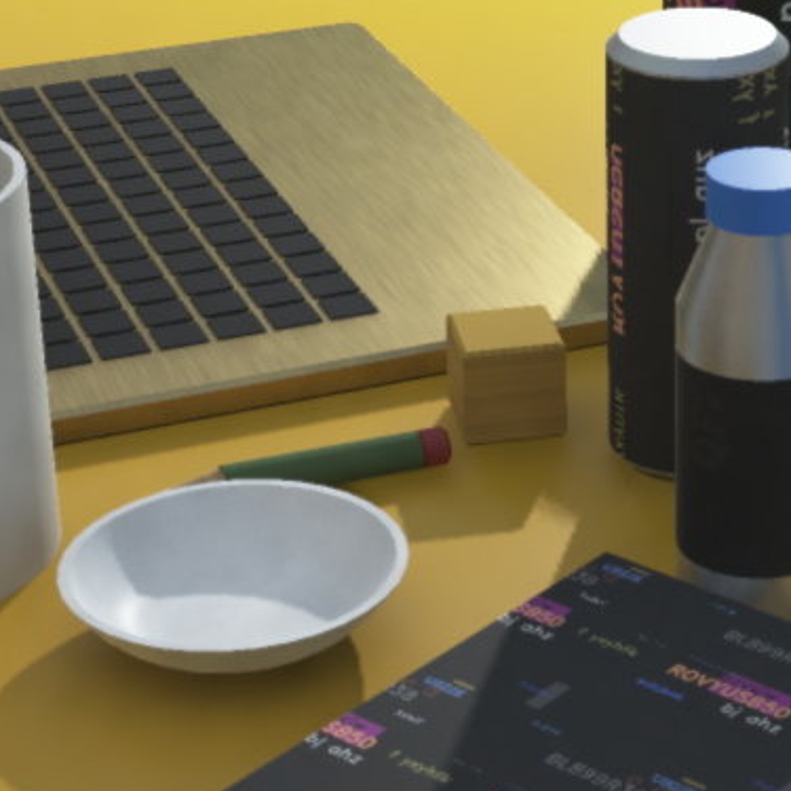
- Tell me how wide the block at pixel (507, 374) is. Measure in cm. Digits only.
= 3.6
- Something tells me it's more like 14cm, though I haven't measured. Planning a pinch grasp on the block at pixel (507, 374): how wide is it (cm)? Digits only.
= 3.6
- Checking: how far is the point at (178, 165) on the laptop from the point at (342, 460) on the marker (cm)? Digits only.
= 24.6
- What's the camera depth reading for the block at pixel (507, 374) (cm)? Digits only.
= 85.6
